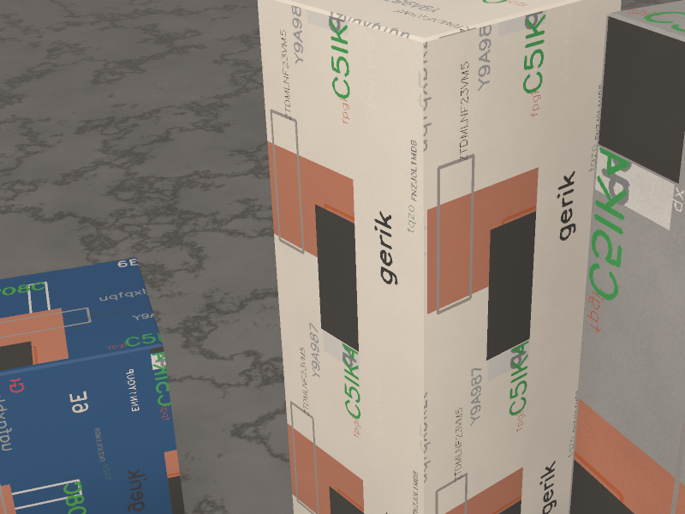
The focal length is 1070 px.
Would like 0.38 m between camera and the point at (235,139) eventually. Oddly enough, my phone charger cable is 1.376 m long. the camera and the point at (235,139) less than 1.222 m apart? yes
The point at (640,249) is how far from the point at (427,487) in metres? 0.099 m
